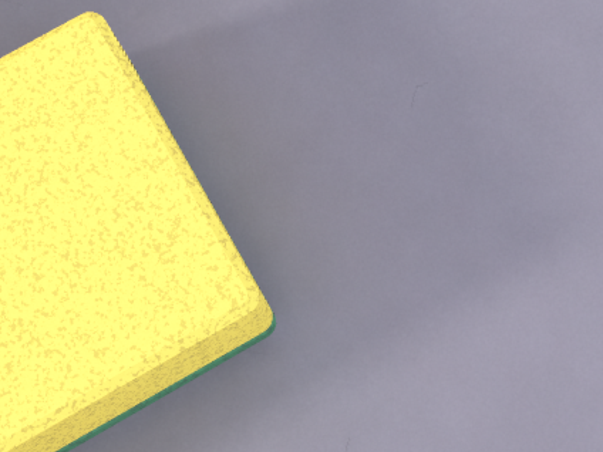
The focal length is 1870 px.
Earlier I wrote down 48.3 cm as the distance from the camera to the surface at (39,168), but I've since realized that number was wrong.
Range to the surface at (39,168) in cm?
38.7 cm

